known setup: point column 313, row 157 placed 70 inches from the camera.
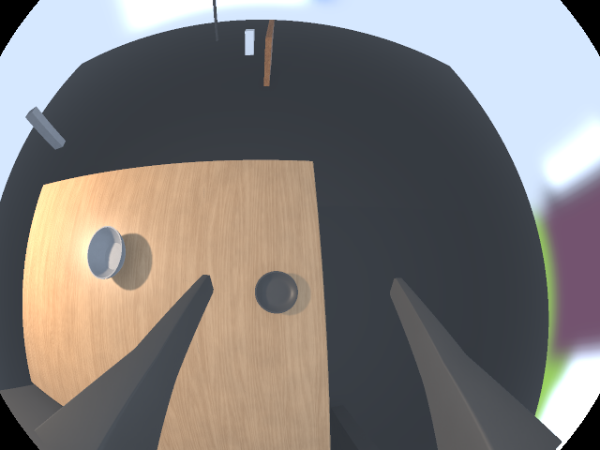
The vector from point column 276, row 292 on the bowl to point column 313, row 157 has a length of 60.4 inches.
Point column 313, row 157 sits 70 inches from the camera.
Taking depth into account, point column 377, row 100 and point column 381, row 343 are 102.6 inches apart.
